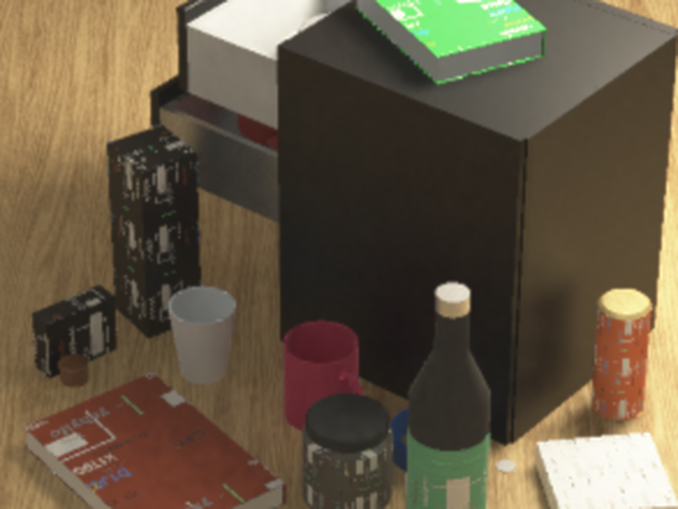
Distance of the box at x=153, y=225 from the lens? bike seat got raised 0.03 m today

around 2.86 m

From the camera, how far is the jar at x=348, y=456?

around 2.63 m

